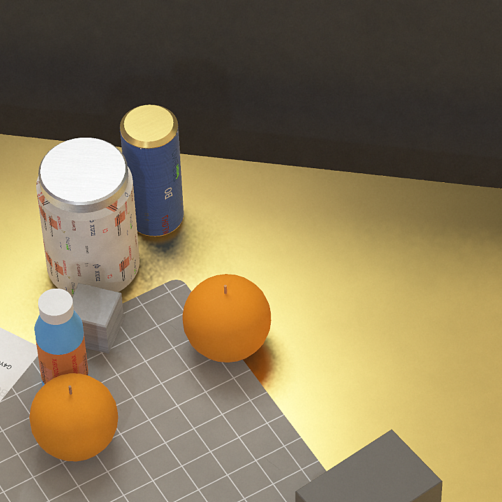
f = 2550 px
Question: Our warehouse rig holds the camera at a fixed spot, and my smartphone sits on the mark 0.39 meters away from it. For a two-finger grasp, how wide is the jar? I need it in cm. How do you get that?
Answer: Distance from the camera ≈ 229.4 cm
Edge pixels: (41, 220), (135, 211)
Apparent size = sqrt((135 - 41)^2 + (220 - 211)^2) = 94 px
True size = distance from the camera * apparent size / focal length = 229.4 * 94 / 2550 = 8.5 cm
